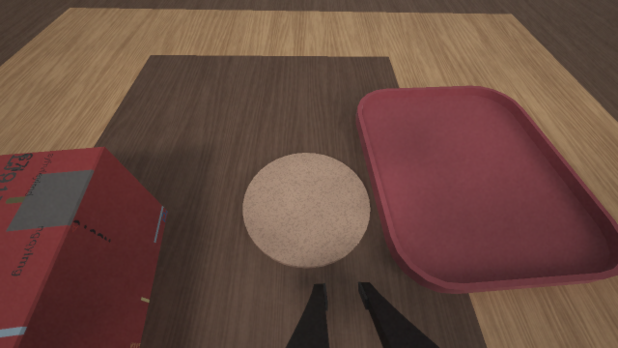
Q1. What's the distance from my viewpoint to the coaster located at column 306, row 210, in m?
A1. 0.19 metres

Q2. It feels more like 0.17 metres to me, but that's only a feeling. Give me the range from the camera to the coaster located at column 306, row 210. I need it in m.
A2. 0.19 metres

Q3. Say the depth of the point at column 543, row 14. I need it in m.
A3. 1.83 metres

